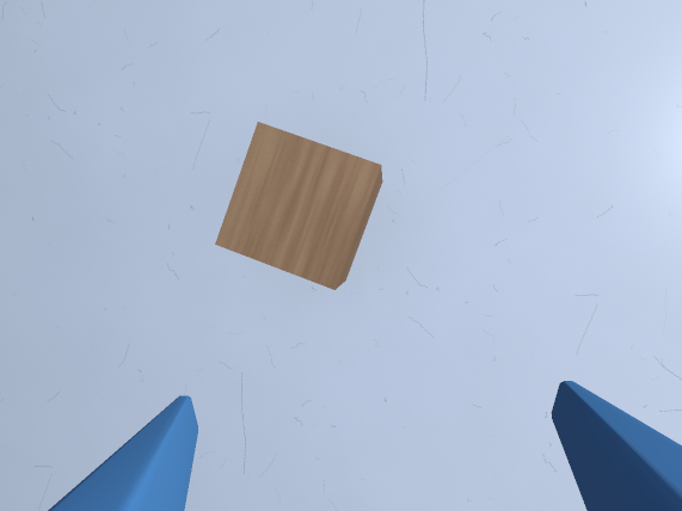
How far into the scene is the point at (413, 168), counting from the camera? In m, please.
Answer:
~0.211 m
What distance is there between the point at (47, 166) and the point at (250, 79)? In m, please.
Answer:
~0.105 m
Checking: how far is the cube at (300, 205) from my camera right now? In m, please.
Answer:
~0.169 m
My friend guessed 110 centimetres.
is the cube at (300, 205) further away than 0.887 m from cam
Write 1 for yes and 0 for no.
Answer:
0
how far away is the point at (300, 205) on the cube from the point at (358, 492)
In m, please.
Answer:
~0.133 m
